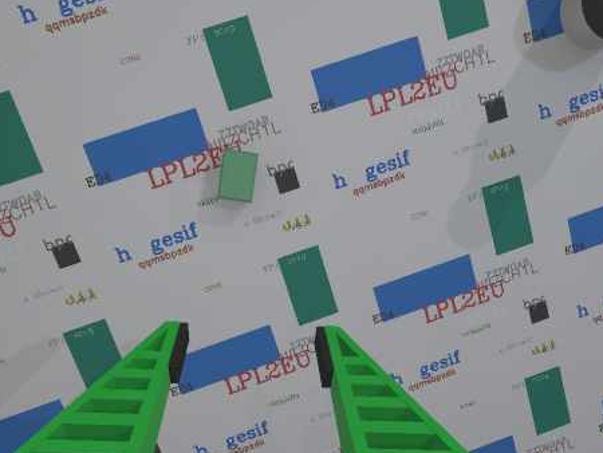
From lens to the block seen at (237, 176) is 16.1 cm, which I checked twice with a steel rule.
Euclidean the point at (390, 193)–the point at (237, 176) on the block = 7.7 cm.
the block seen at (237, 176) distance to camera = 16.1 cm.
